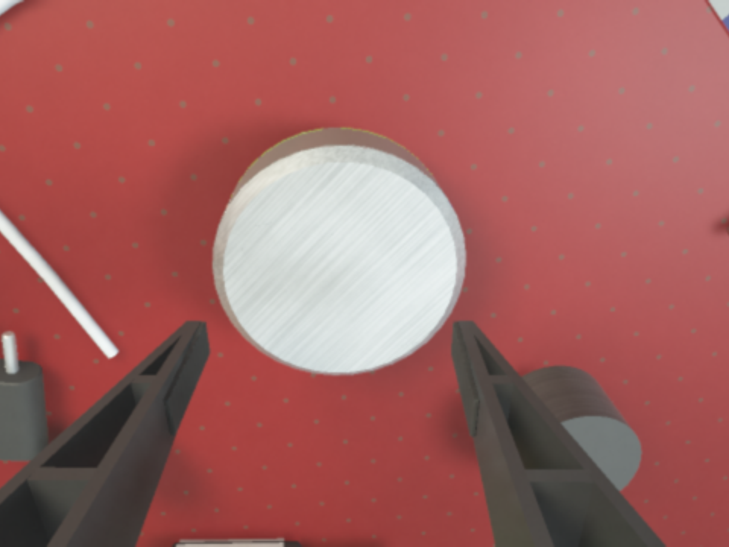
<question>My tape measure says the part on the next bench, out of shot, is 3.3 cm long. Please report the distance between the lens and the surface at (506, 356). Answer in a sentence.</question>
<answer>The z-distance from the camera to the surface at (506, 356) is 25.1 cm.</answer>
